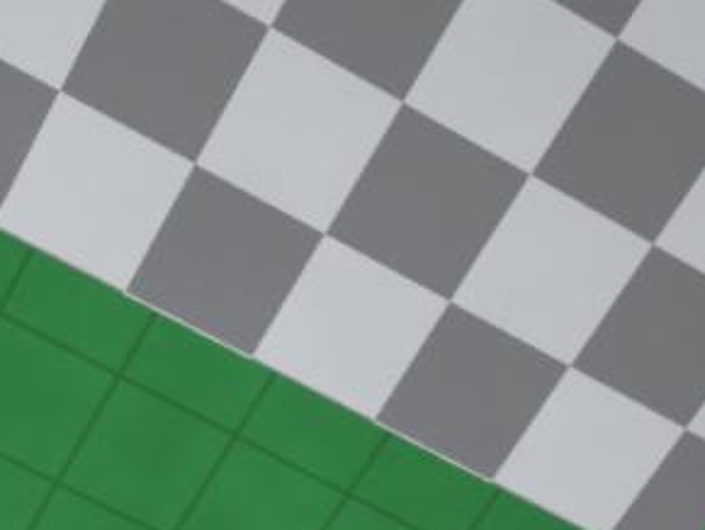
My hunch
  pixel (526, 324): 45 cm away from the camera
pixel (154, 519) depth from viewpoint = 40 cm
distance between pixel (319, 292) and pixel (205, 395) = 5 cm
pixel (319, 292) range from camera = 38 cm
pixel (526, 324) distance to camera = 39 cm
